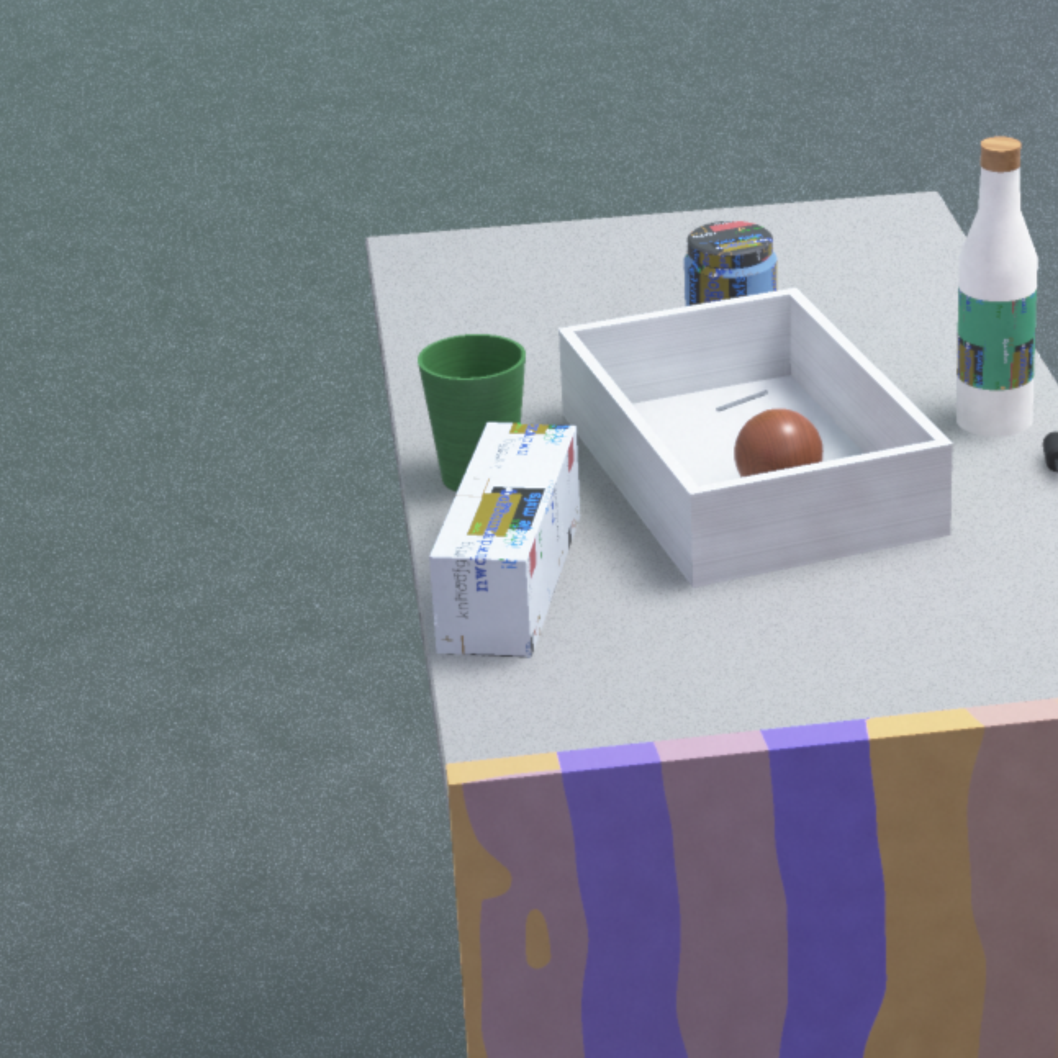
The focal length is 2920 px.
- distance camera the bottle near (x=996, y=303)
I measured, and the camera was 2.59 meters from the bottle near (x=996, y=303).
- 2.59 meters
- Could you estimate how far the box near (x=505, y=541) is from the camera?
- 2.3 meters
